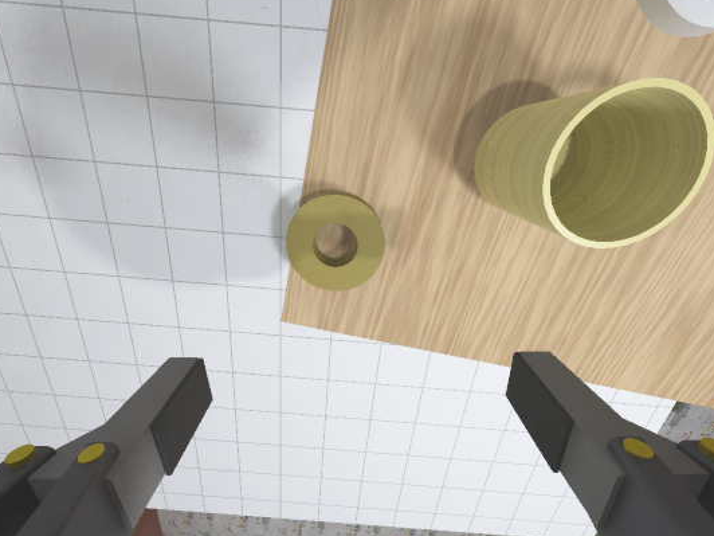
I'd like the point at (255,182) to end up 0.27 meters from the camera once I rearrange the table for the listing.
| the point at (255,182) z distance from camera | 0.23 meters |
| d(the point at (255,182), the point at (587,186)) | 0.22 meters |
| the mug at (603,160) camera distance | 0.2 meters |
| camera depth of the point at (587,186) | 0.21 meters |
